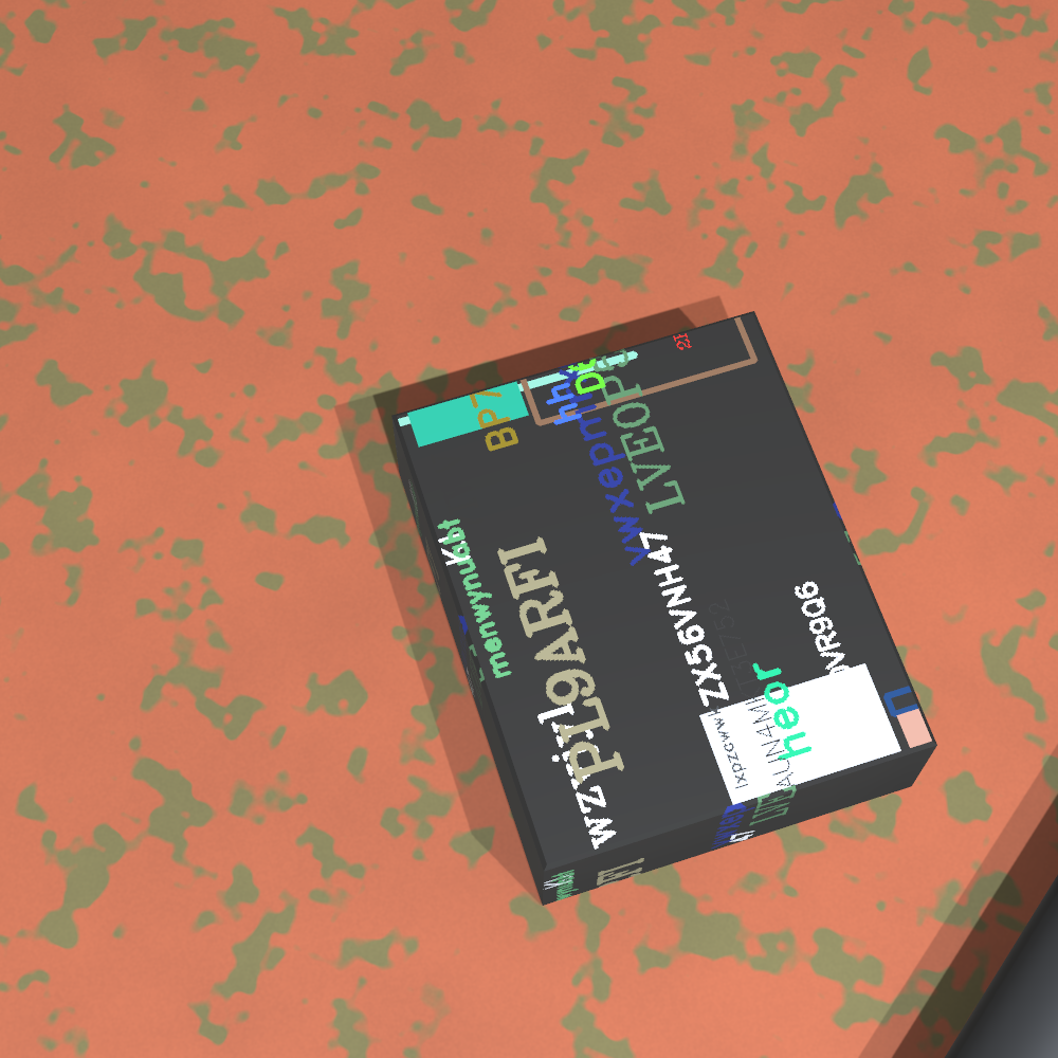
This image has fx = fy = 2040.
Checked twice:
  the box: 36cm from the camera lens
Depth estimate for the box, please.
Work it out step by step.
Distance from the camera = 36.0 cm (given)
No estimate is needed, so the answer is 36.0 cm.
